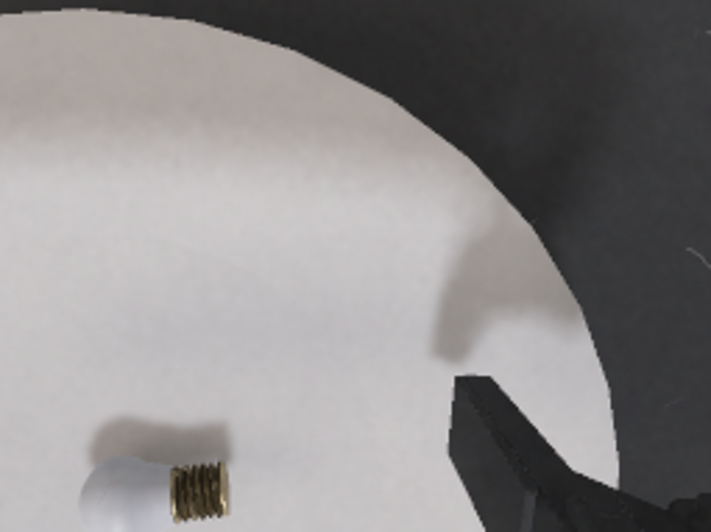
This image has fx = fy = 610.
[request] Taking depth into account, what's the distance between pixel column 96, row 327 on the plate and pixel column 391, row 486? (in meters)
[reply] 0.082
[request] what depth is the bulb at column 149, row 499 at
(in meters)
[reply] 0.138
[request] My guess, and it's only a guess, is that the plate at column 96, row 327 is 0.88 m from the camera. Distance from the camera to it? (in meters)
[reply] 0.138
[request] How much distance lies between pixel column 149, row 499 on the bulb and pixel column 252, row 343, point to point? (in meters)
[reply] 0.04
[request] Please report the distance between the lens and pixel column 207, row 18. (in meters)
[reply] 0.12
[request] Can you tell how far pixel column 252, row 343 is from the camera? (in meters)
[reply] 0.146
